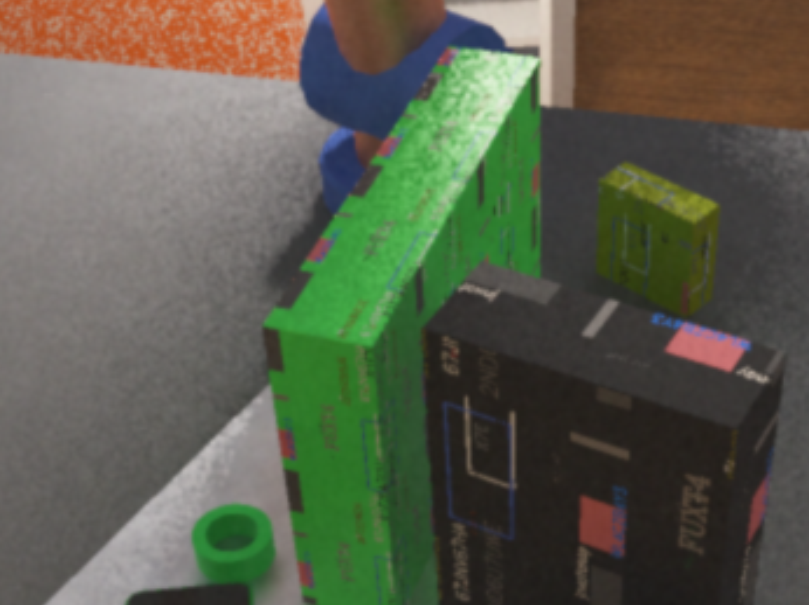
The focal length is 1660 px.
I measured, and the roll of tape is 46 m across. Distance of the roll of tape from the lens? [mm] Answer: 1005 millimetres
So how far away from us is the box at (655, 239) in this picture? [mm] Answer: 1123 millimetres
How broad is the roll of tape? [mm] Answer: About 46 millimetres, going by the photo. Is 46 m a typo?
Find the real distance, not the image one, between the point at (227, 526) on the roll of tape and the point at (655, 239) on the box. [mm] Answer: 355 millimetres
